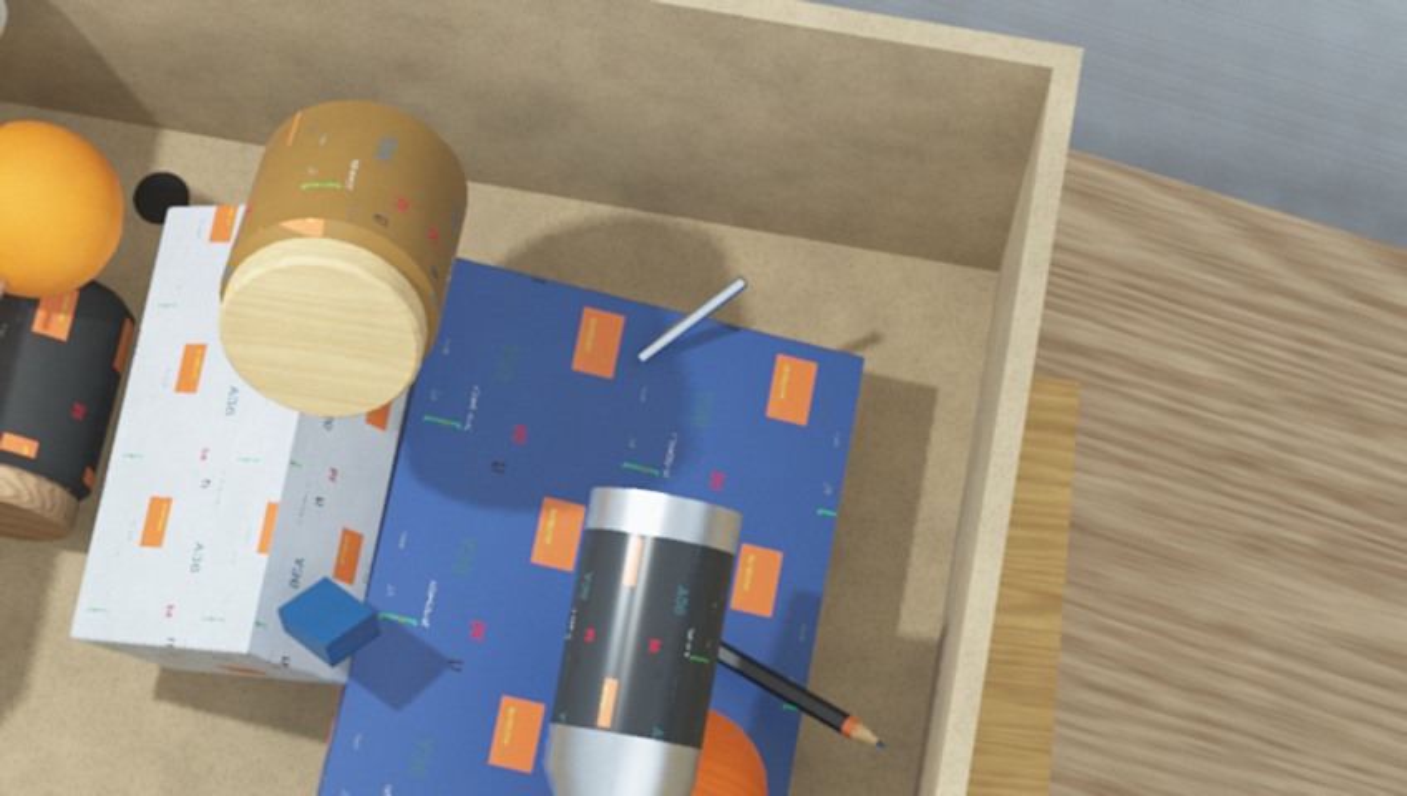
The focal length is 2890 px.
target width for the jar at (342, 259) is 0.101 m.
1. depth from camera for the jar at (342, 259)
1.021 m or so.
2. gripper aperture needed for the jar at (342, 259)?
Somewhere near 0.079 m.
